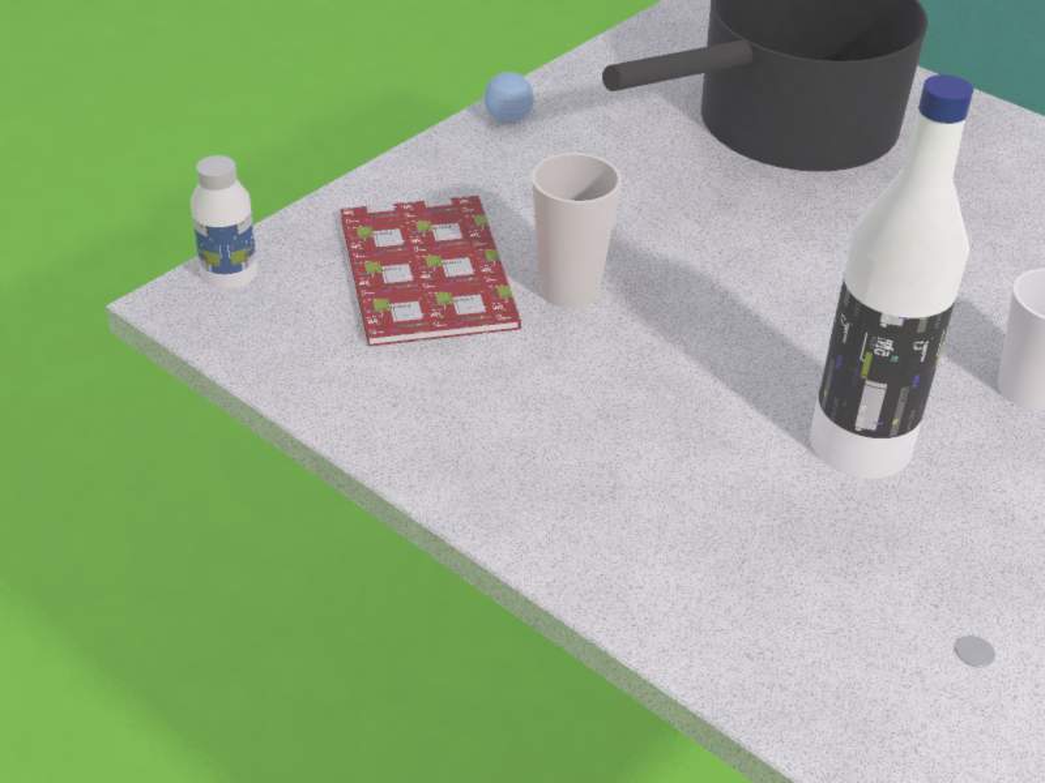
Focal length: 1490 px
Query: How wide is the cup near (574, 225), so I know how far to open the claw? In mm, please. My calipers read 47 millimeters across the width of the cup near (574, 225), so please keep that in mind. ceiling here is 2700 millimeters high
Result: 47 millimeters
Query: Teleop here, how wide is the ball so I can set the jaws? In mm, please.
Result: 36 millimeters
